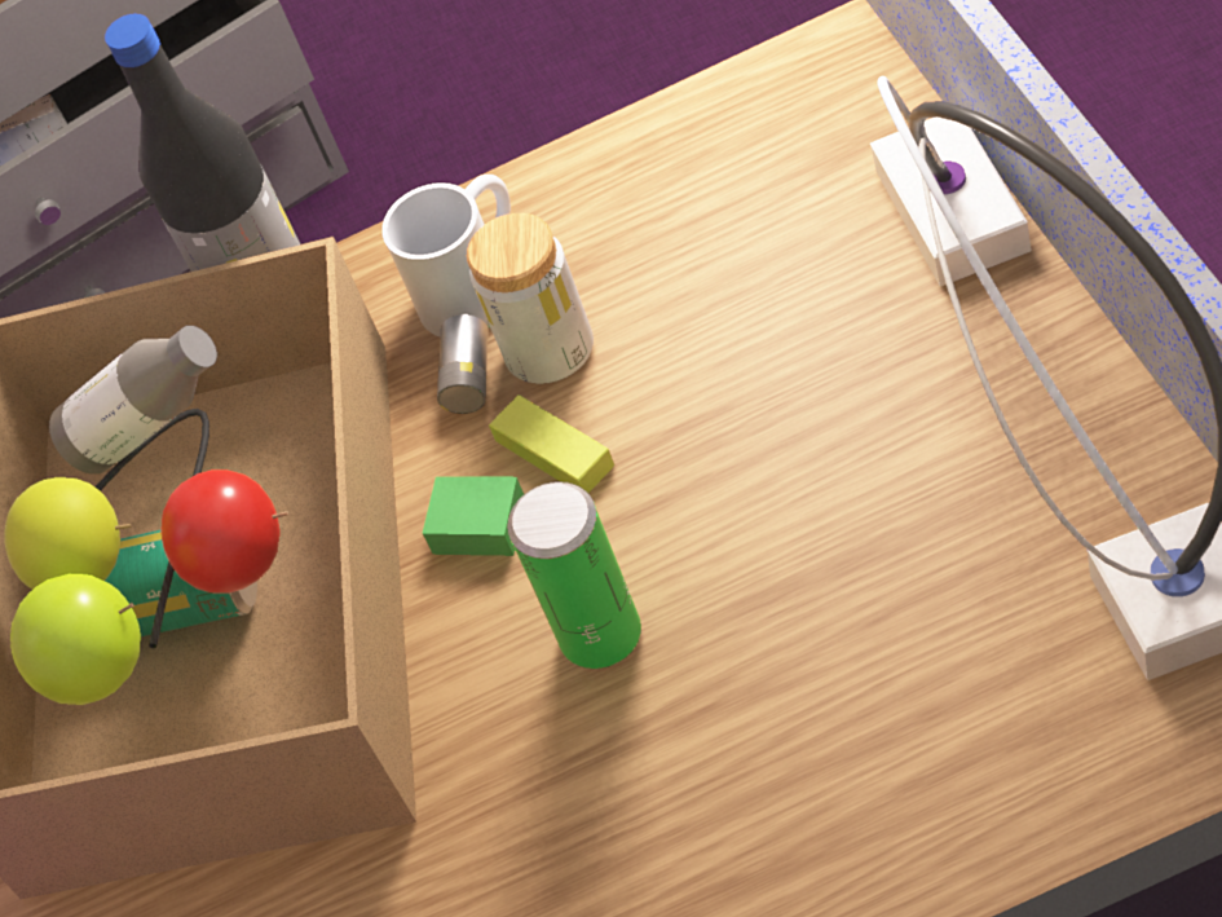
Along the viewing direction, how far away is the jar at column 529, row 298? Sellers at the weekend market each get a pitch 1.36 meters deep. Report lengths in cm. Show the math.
Actual span ≈ 12.1 cm
Endpoints: (497, 217), (562, 378)
Apparent span = sqrt((562 - 497)^2 + (378 - 217)^2) = 174 px
Focal length ≈ 2400 px
Depth = focal length * actual span / apparent span = 2400 * 12.1 / 174 = 166.9 cm
